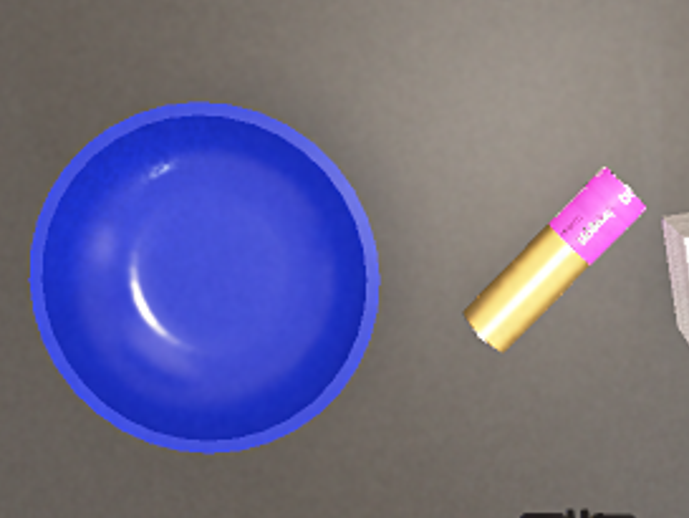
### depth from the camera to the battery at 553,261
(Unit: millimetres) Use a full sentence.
The battery at 553,261 sits 267 mm from the camera.

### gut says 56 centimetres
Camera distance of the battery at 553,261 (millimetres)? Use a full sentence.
Seen from the camera, the battery at 553,261 lies at a depth of 267 mm.

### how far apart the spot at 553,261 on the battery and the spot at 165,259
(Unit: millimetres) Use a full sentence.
Taking depth into account, the spot at 553,261 on the battery and the spot at 165,259 are 97 mm apart.

